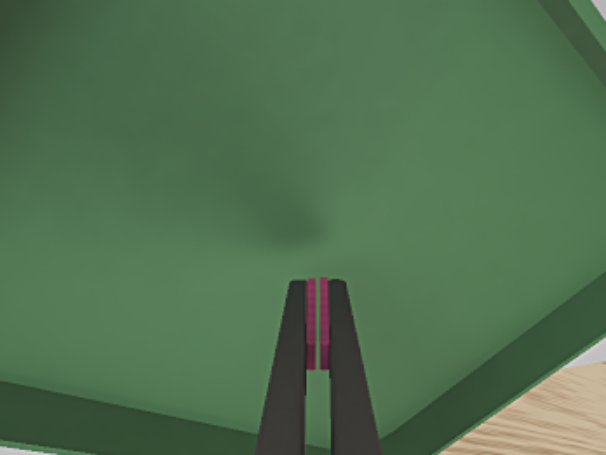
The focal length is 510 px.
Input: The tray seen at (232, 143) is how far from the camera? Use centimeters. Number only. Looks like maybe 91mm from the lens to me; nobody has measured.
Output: 11.9
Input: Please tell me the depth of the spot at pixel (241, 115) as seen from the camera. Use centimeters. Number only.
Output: 11.5
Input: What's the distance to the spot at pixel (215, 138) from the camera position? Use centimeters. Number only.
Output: 11.7
